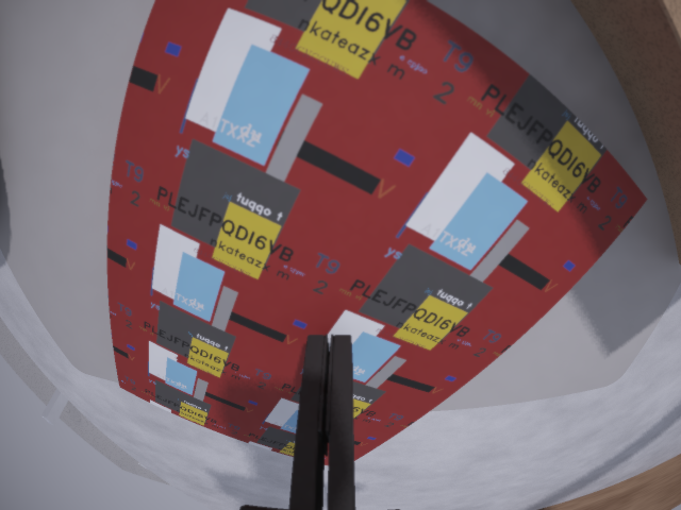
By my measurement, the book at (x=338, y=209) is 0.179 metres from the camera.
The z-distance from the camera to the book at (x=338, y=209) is 0.179 metres.
